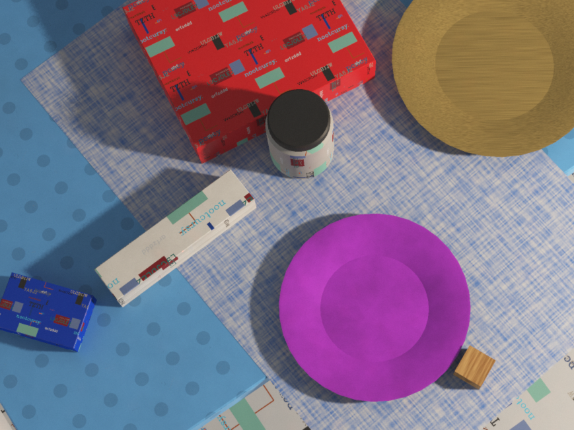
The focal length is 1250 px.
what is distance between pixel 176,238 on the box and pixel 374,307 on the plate 0.23 m
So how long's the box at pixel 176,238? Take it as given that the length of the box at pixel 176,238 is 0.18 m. 0.18 m
